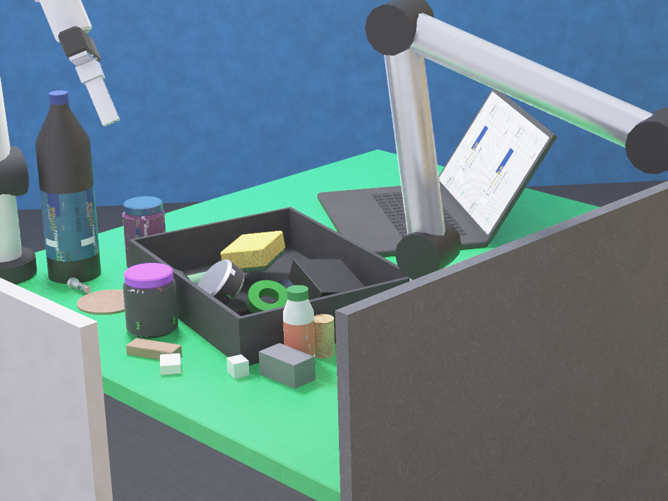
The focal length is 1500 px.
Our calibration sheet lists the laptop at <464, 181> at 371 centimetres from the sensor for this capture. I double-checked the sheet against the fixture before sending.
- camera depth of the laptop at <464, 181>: 371 centimetres.
